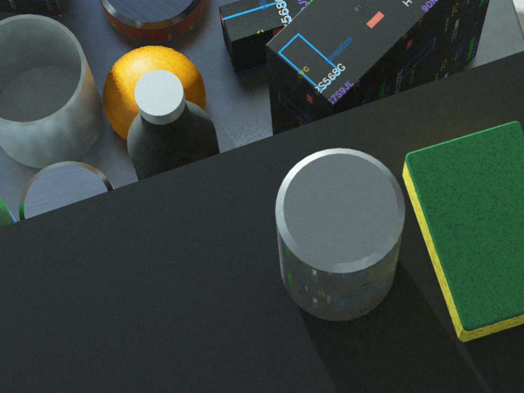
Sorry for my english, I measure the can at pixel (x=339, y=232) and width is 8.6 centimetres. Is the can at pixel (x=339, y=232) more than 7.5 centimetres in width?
Yes.
